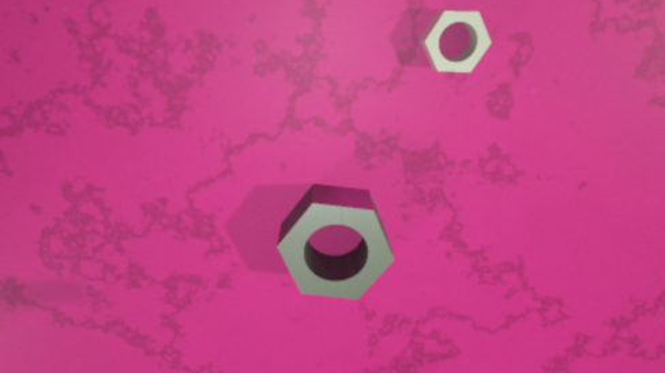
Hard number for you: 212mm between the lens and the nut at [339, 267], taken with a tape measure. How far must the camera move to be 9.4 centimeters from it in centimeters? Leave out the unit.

11.8

